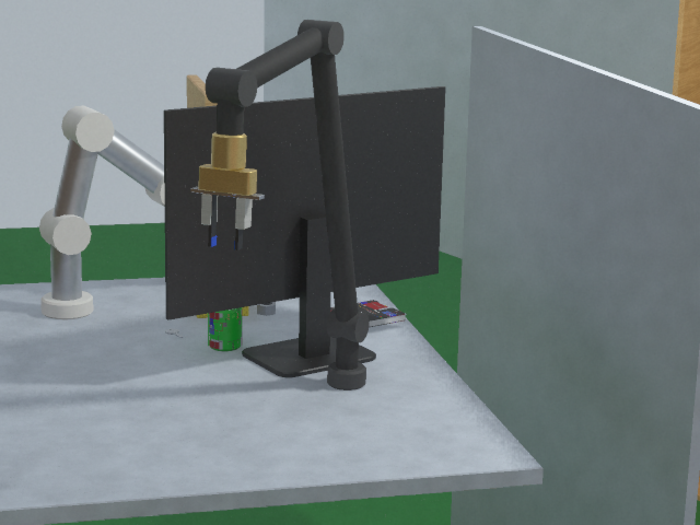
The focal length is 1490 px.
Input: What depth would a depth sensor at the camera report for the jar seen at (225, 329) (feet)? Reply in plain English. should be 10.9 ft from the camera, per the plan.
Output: Seen from the camera, the jar seen at (225, 329) lies at a depth of 9.4 ft.
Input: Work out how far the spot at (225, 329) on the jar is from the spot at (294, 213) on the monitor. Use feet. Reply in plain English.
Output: Going straight from the spot at (225, 329) on the jar to the spot at (294, 213) on the monitor covers 0.9 ft.
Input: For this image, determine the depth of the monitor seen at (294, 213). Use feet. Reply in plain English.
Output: The monitor seen at (294, 213) has a depth from the camera of 9.1 ft.
